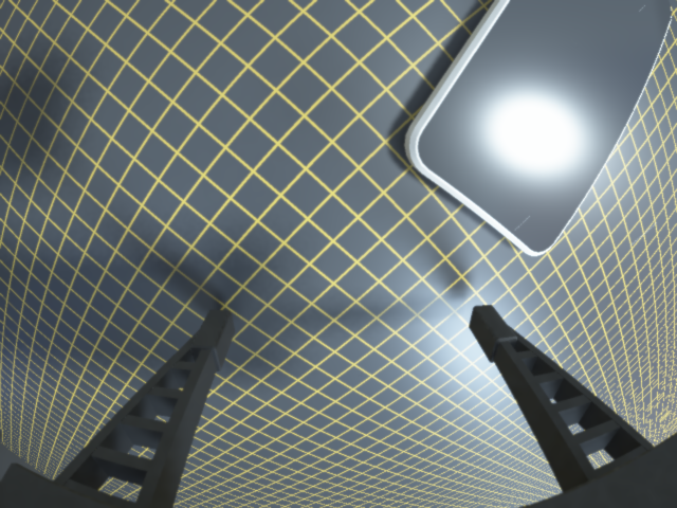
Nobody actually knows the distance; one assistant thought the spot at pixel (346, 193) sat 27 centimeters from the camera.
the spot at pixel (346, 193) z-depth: 10.3 centimeters
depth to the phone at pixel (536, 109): 8.7 centimeters
